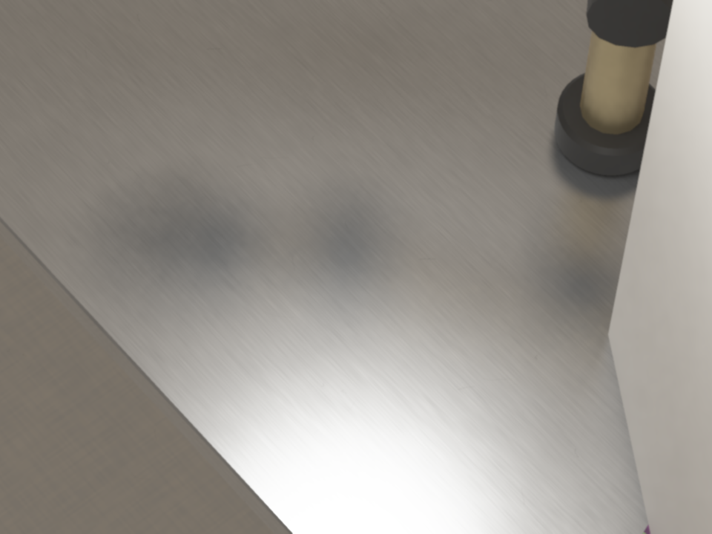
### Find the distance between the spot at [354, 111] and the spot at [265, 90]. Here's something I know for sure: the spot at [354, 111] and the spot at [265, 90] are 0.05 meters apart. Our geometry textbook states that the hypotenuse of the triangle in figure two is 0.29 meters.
0.05 meters

